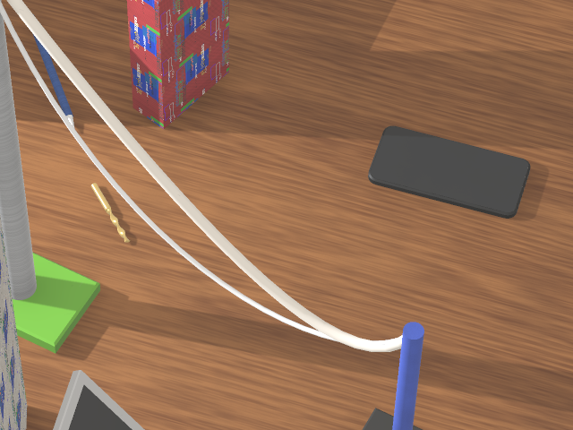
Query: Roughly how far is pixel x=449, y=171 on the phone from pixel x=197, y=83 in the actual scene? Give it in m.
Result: 0.25 m.
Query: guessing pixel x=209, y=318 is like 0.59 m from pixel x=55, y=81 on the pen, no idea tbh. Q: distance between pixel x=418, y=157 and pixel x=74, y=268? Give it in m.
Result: 0.34 m.
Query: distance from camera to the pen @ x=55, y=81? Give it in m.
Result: 2.16 m.
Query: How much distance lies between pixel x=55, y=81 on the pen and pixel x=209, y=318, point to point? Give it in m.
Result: 0.3 m.
